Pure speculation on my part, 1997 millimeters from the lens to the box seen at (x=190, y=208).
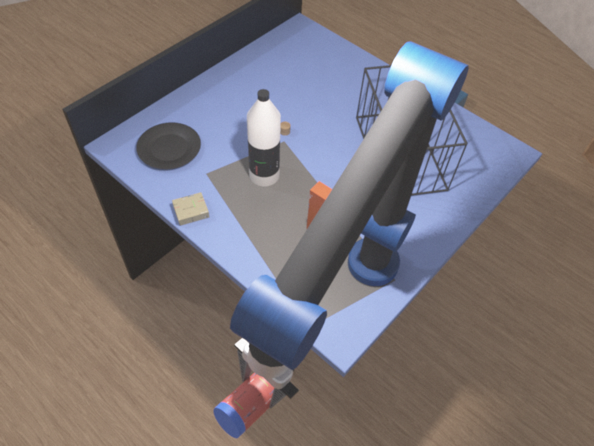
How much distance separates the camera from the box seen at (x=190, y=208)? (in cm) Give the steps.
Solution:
Actual size ≈ 8.3 cm
Endpoints: (175, 213), (205, 204)
Size in pixels = √((205 - 175)² + (213 - 204)²) = 31 px
Focal length ≈ 560 px
Depth = focal length · actual size / size in pixels = 560 · 8.3 / 31 = 149.9 cm
